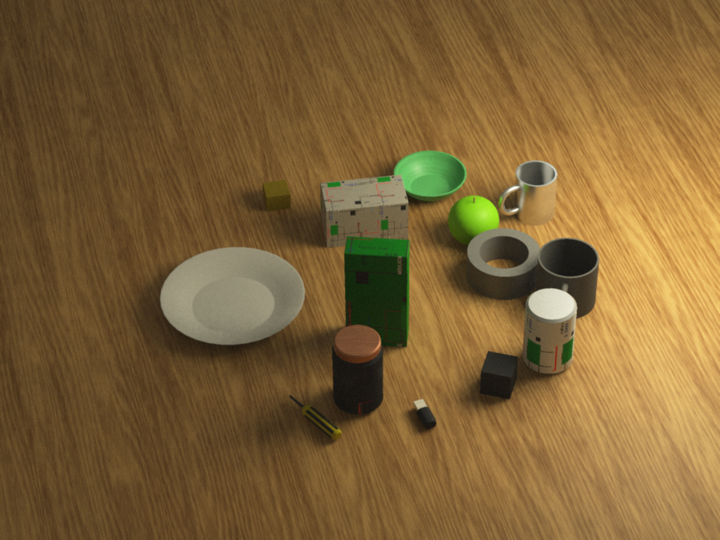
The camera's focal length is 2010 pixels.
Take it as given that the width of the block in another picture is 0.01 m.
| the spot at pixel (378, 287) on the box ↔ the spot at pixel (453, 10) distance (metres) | 0.89 |
